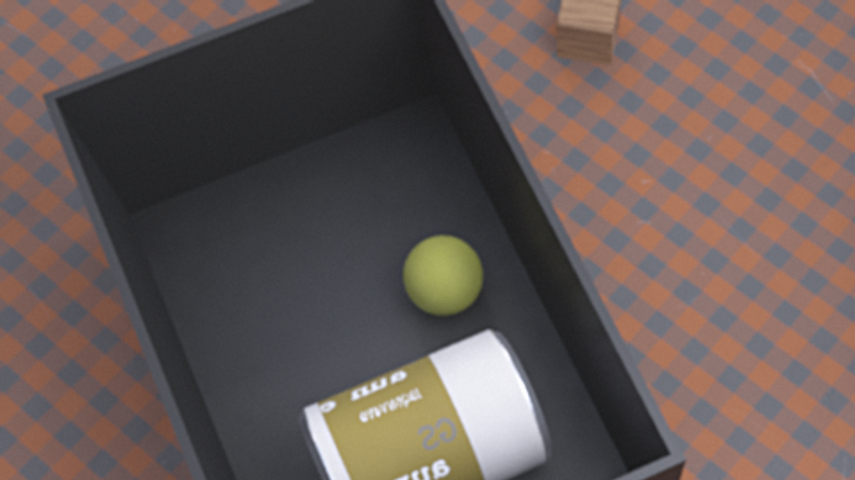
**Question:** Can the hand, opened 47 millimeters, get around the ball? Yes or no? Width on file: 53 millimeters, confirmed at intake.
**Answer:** No

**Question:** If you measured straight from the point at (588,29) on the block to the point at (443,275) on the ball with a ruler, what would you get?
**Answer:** 230 millimeters

